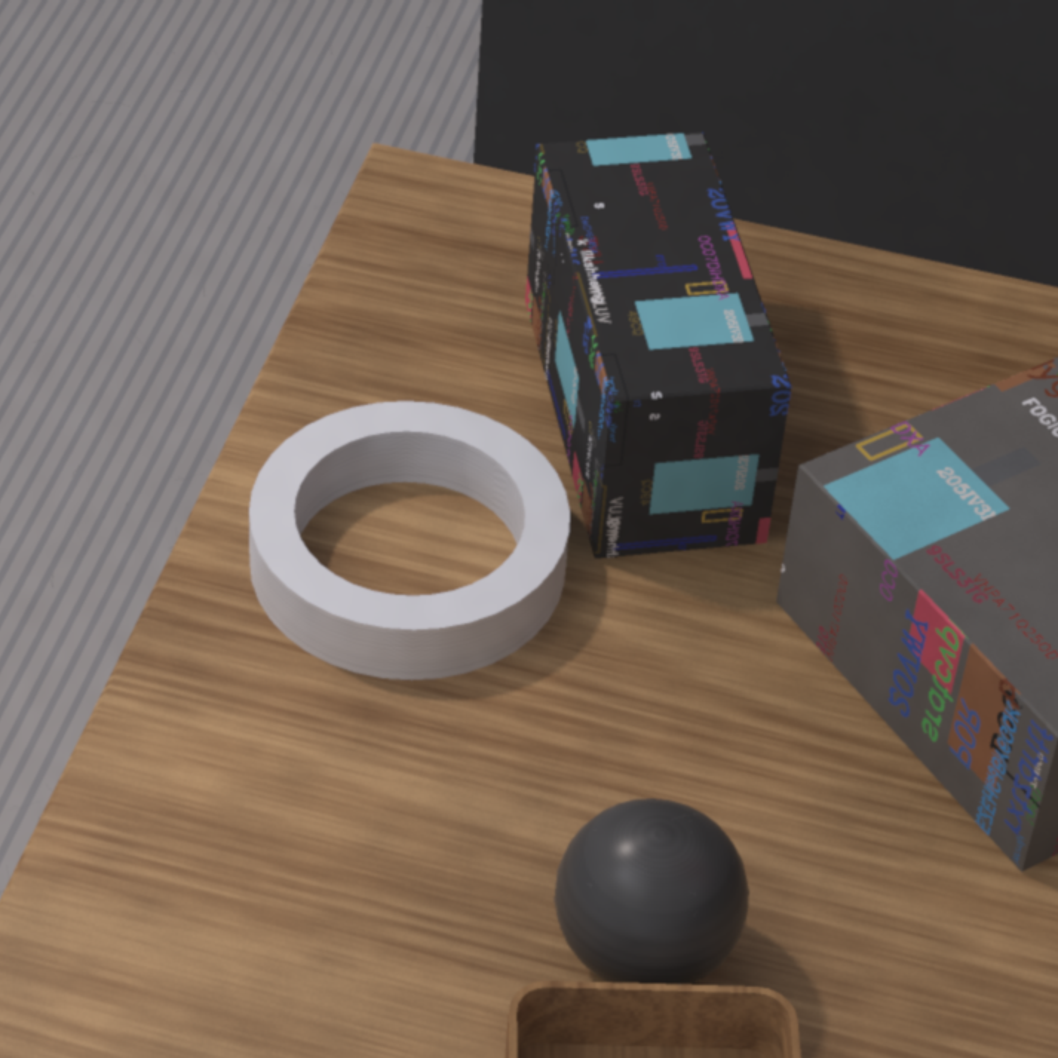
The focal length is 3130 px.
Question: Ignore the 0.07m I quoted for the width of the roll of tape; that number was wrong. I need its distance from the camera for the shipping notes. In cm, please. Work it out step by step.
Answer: Real span ≈ 10.3 cm
Opposite edges: (250, 540), (567, 540)
Span in pixels = 567 − 250 = 317 px
Distance = focal length × real span / span in pixels = 3130 × 10.3 / 317 = 101.7 cm
